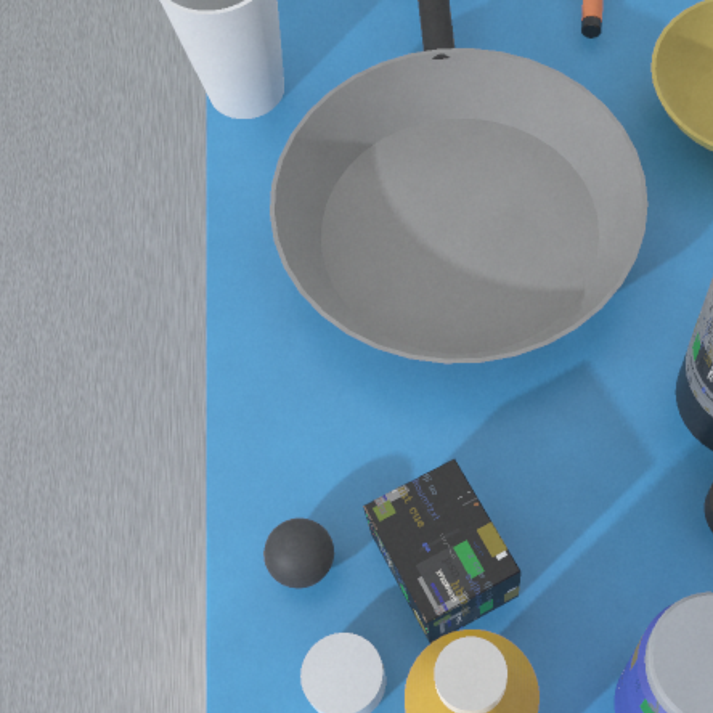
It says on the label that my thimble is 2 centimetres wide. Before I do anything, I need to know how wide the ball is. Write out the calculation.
Depth ≈ 63.5 cm
Edge pixels: (264, 552), (333, 552)
Apparent size = 333 − 264 = 69 px
Focal length ≈ 1140 px
Real size = depth × apparent size / focal length = 63.5 × 69 / 1140 = 3.8 cm
